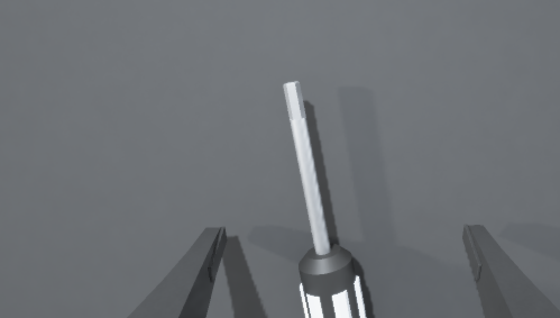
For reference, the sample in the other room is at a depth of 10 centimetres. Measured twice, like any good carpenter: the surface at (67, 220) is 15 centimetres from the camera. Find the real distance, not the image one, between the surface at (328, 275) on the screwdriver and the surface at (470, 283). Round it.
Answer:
~5 centimetres.
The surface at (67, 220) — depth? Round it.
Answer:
15 centimetres.
